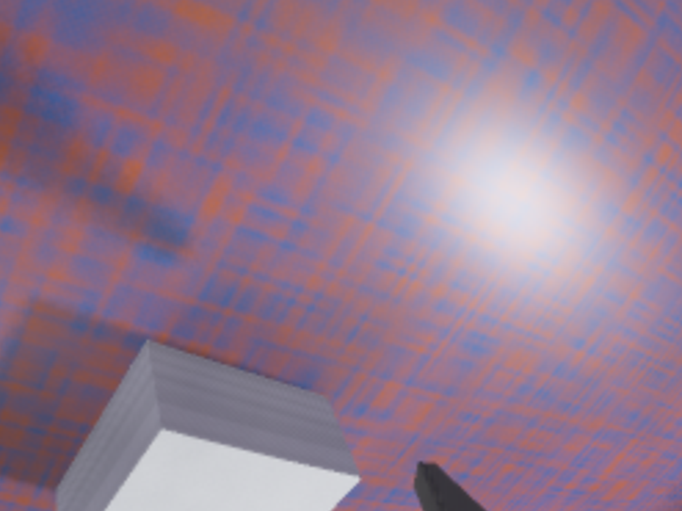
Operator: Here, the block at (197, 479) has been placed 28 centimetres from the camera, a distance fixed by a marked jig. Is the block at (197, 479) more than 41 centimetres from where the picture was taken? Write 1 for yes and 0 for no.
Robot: 0
